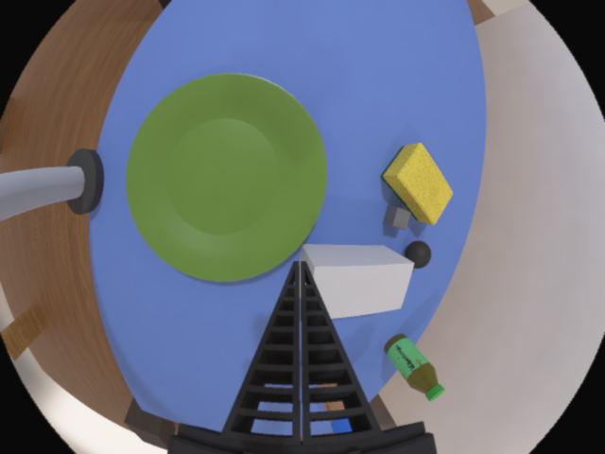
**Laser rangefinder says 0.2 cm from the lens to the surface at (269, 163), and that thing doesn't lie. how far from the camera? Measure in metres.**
Roughly 0.2 meters. The 0.2 cm figure must have the wrong number or unit.

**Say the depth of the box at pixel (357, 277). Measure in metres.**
0.177 meters

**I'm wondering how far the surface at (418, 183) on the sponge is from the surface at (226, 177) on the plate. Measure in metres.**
0.214 meters

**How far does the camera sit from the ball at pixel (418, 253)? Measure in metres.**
0.228 meters

